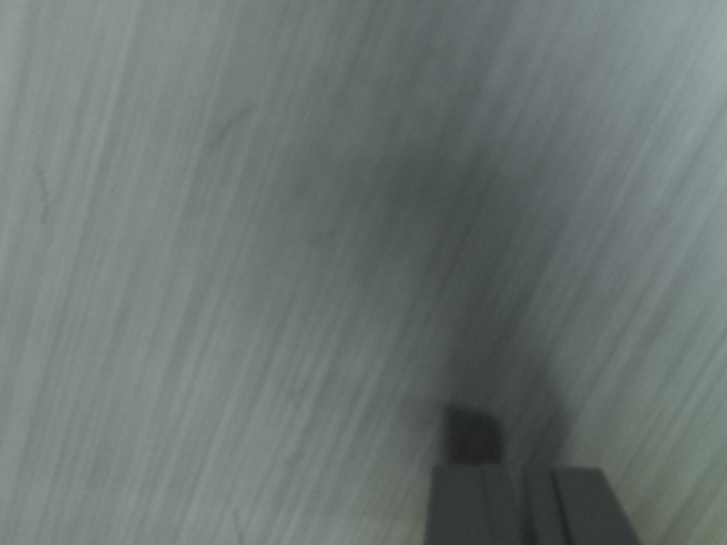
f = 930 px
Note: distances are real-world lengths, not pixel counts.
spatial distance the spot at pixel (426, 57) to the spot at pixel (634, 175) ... 1.8 centimeters
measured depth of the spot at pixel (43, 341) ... 7.8 centimeters
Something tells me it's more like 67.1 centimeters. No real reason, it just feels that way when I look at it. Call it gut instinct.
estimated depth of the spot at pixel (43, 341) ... 7.8 centimeters
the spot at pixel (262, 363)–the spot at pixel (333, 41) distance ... 2.7 centimeters
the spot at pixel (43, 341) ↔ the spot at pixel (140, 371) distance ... 0.8 centimeters
